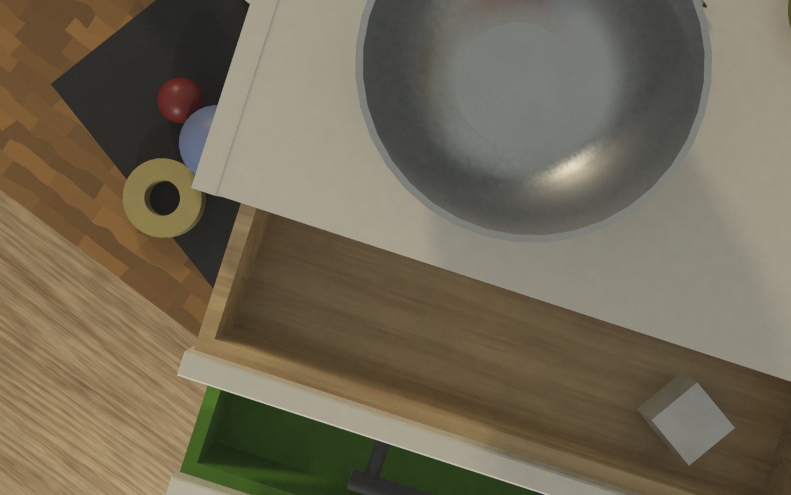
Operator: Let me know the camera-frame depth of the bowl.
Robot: approximately 43.7 cm
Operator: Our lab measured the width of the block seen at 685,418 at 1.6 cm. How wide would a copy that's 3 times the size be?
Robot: 4.8 cm
